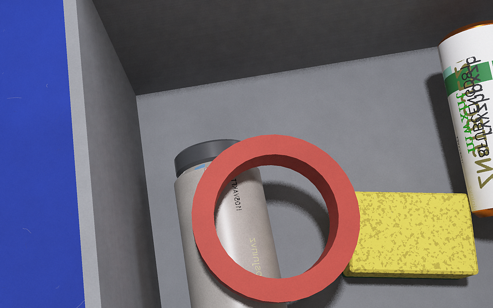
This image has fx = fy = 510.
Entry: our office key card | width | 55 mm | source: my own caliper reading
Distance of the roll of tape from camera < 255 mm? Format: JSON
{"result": false}
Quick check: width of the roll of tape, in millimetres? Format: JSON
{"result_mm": 102}
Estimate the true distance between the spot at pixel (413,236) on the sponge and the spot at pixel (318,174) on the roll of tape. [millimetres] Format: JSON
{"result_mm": 91}
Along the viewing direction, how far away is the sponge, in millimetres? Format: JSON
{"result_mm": 356}
